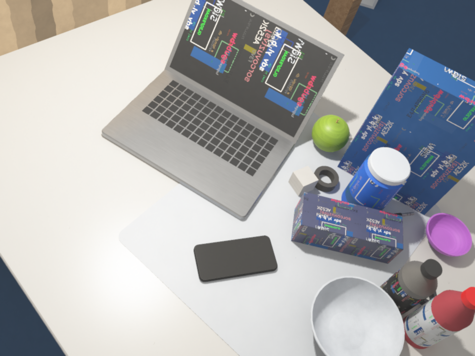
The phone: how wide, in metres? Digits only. 0.067
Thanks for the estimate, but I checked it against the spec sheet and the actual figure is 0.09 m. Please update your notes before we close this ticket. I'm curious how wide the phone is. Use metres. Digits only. 0.09
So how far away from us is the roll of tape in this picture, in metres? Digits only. 1.343
